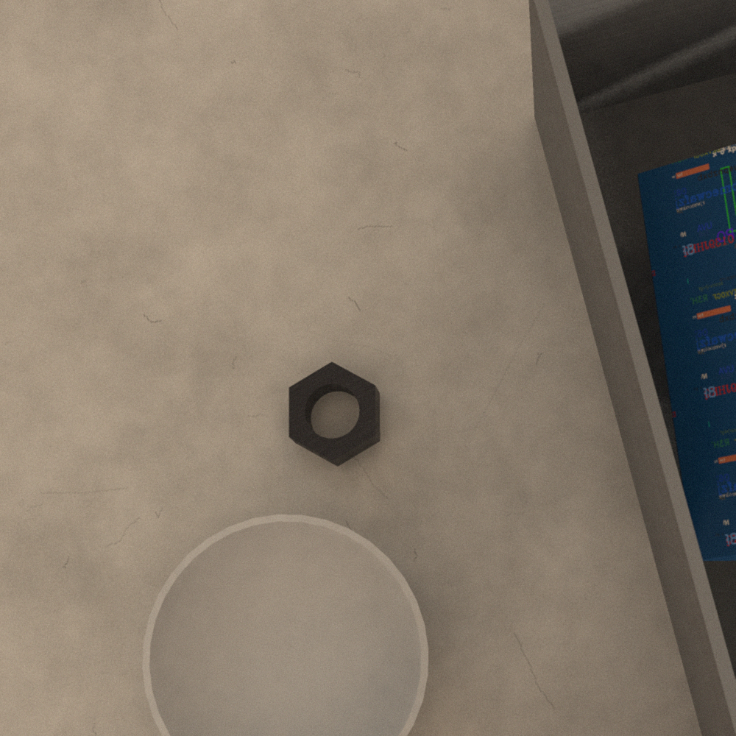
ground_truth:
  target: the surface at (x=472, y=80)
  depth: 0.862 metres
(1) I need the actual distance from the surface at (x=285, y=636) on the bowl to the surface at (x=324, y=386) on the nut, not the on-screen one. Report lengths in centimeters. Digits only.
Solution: 11.2
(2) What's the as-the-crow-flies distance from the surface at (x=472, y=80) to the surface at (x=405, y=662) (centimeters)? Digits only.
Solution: 26.9
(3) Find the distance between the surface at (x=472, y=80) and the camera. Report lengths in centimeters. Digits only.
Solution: 86.2
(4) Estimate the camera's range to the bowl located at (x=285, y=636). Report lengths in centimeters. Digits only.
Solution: 82.2
